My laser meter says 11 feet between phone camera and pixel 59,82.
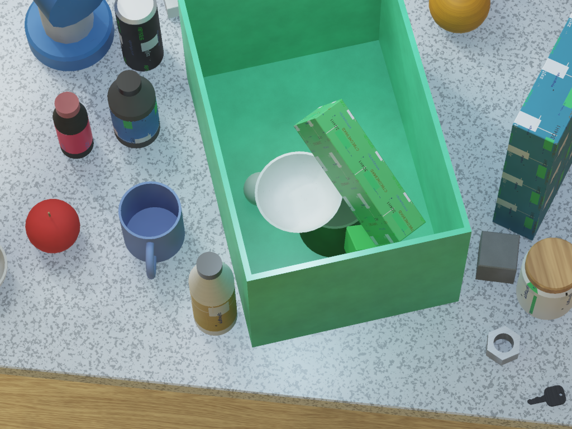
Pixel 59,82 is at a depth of 11 feet.
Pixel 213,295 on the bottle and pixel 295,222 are 0.6 feet apart.
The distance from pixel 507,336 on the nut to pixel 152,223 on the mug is 2 feet.
